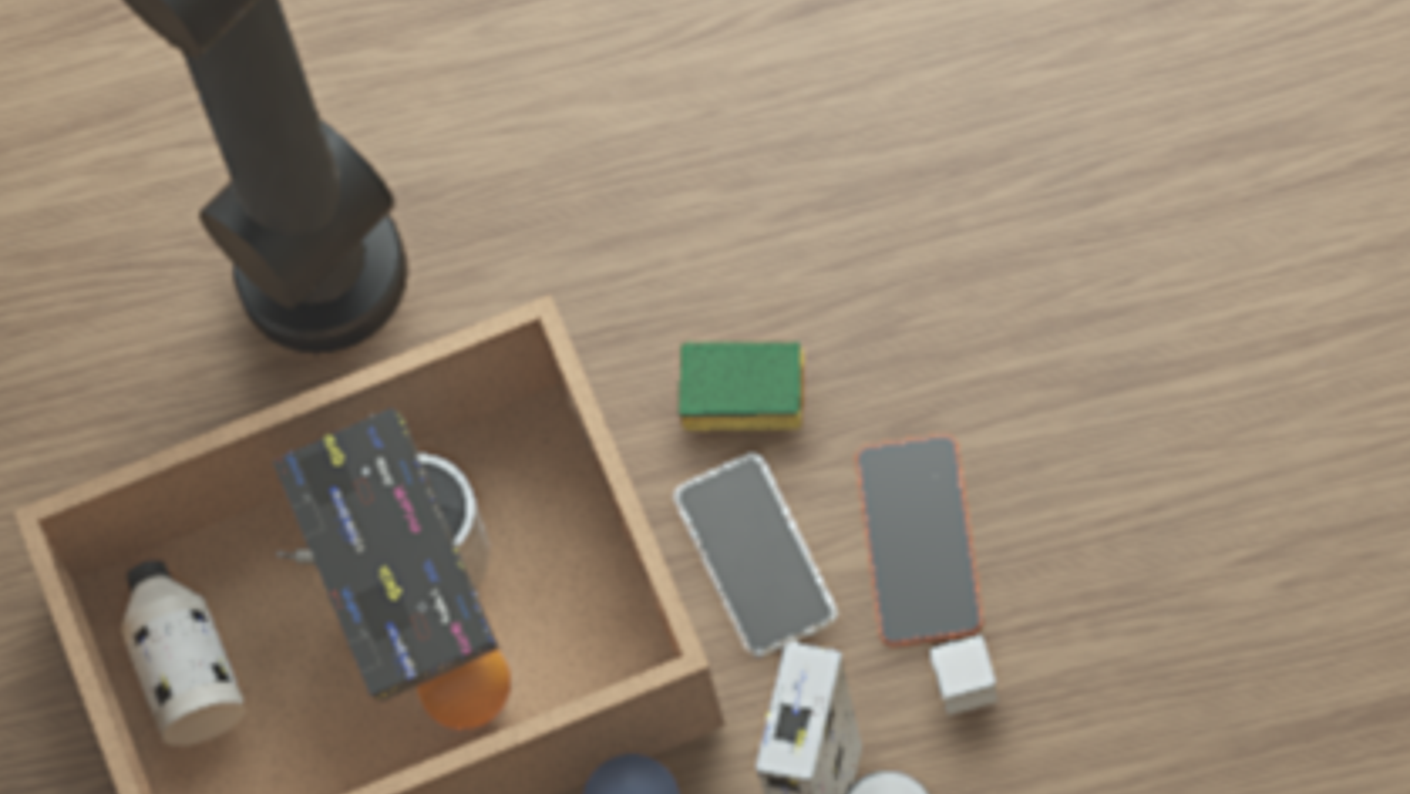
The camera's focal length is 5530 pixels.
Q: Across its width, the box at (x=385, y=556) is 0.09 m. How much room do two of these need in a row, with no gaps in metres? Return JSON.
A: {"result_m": 0.18}
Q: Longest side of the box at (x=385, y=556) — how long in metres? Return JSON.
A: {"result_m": 0.18}
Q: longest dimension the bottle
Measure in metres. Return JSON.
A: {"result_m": 0.13}
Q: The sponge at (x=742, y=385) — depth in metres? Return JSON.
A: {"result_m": 3.81}
